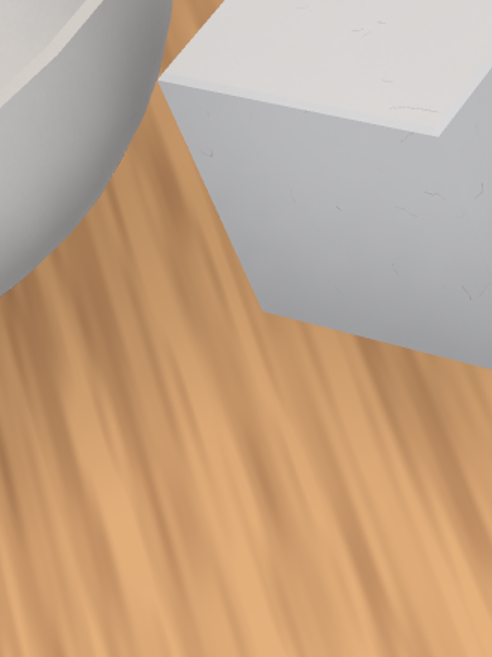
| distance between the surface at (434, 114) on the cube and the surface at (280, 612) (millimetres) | 74 |
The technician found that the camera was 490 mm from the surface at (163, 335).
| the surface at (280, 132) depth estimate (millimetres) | 445 |
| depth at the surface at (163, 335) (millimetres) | 490 |
